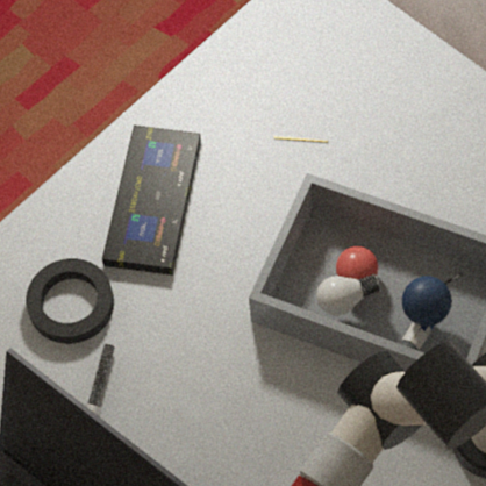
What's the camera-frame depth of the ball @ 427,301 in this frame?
1.94 m.
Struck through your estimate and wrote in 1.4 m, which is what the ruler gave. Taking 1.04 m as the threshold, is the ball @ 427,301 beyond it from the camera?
Yes.
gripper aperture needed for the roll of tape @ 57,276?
0.08 m.
